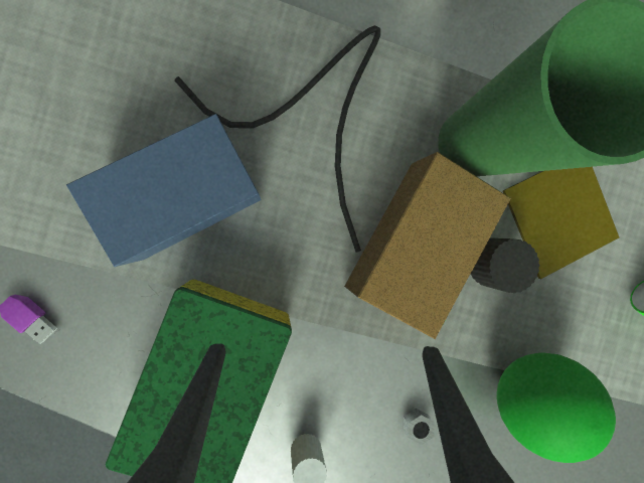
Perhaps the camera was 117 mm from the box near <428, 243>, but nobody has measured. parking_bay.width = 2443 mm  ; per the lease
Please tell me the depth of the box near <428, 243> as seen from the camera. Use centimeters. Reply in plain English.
Along the camera's viewing axis, the box near <428, 243> is 22 cm out.

